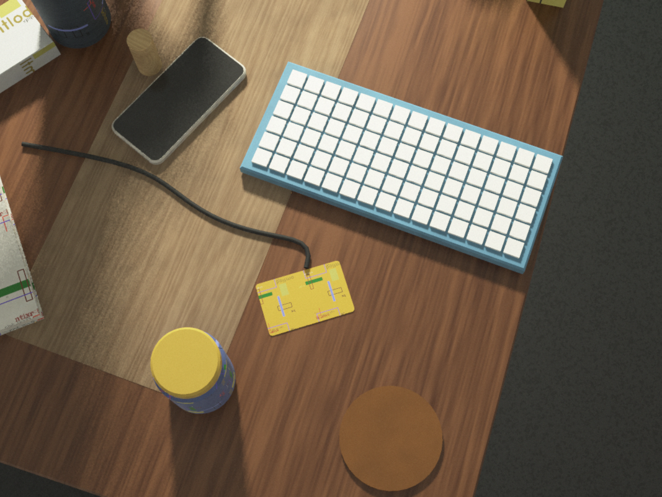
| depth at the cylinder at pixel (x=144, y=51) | 0.89 m |
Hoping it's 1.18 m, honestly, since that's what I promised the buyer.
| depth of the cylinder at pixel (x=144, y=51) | 0.89 m |
